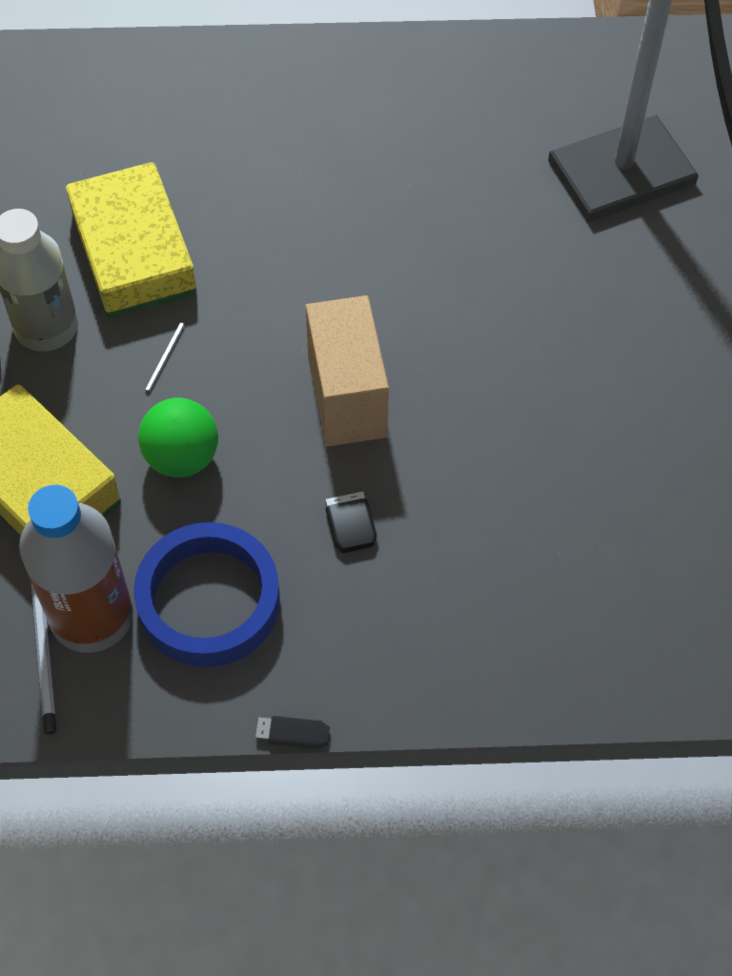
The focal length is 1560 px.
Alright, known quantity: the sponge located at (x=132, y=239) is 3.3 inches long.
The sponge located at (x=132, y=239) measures 2.1 inches across.
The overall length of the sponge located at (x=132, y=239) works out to 3.3 inches.
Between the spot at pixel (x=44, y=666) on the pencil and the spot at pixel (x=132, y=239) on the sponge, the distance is 10 inches.
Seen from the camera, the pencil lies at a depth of 30.5 inches.
